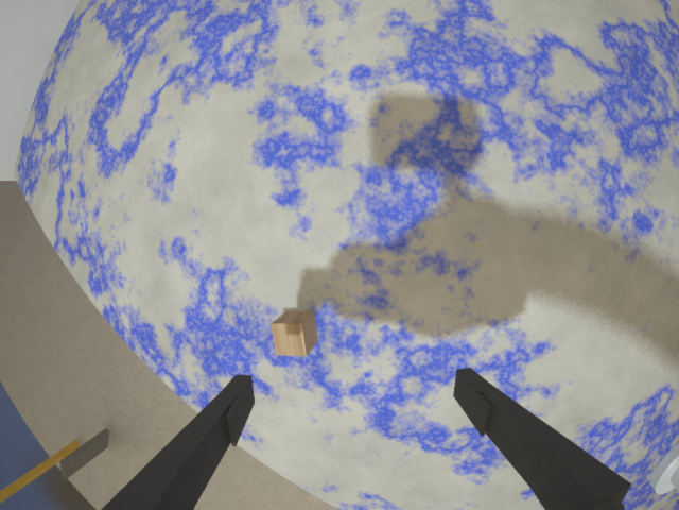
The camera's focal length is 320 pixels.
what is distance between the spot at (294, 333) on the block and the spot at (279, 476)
Around 140.5 cm.
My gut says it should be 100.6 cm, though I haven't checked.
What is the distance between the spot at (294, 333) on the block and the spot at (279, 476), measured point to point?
Roughly 140.5 cm in a straight line.
